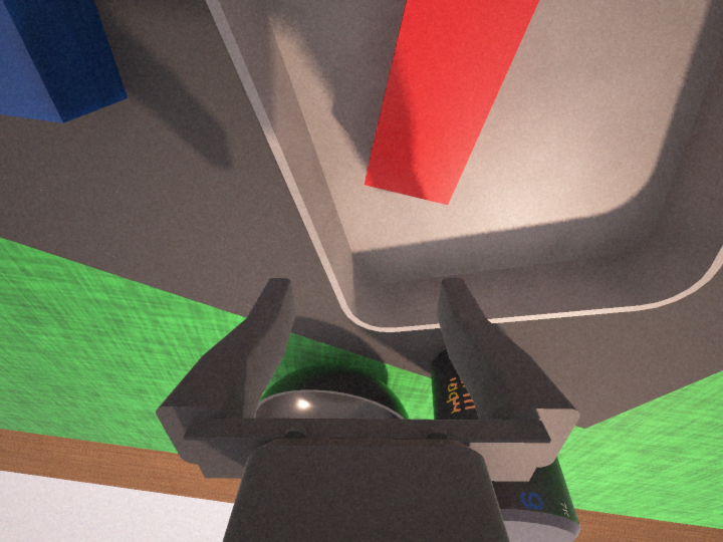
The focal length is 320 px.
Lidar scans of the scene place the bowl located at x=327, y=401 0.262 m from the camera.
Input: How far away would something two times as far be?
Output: 0.524 m
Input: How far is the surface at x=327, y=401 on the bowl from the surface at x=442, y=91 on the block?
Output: 0.24 m
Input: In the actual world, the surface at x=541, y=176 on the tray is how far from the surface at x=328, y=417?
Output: 0.233 m
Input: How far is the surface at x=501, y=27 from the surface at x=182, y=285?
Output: 0.193 m
